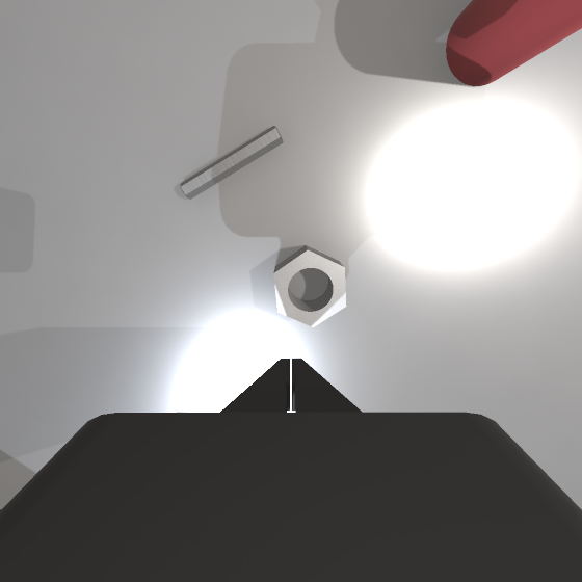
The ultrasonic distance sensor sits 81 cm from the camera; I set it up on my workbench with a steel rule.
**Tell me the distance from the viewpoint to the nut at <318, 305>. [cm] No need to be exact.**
Close to 17 cm.

